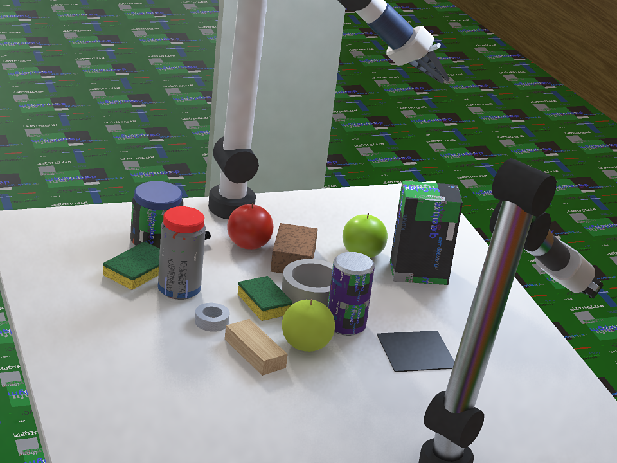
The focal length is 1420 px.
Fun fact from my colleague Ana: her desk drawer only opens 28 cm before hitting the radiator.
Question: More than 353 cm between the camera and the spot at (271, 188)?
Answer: Yes.

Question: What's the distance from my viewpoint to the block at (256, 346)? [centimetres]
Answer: 218 cm.

